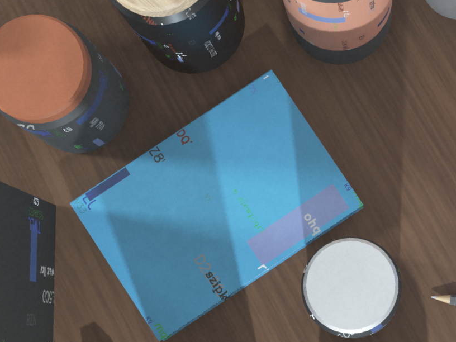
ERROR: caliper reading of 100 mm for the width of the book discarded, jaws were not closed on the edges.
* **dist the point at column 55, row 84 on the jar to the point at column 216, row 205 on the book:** 149 mm
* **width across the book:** 120 mm
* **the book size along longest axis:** 174 mm
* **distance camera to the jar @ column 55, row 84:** 709 mm
